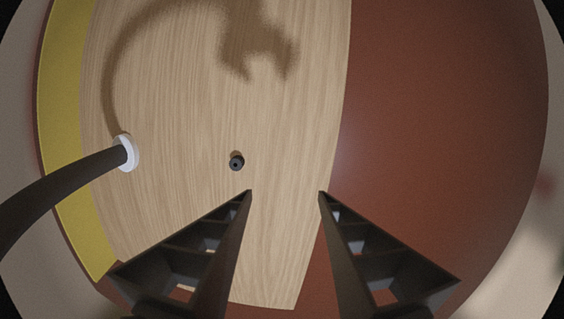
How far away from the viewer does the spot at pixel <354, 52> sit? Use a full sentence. Relative to the camera, the spot at pixel <354, 52> sits at a depth of 36 inches.
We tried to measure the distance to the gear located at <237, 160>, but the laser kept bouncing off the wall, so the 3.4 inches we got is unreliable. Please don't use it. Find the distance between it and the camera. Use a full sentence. The camera is separated from the gear located at <237, 160> by 12.5 inches.
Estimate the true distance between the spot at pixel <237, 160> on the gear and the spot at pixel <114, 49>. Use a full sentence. Measured point to point, the spot at pixel <237, 160> on the gear and the spot at pixel <114, 49> are 16.8 inches apart.
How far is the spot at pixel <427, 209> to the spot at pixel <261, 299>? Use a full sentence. The Euclidean distance from the spot at pixel <427, 209> to the spot at pixel <261, 299> measures 56.8 inches.
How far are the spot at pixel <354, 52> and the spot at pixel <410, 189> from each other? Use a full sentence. A string stretched from the spot at pixel <354, 52> to the spot at pixel <410, 189> would measure 39.3 inches.
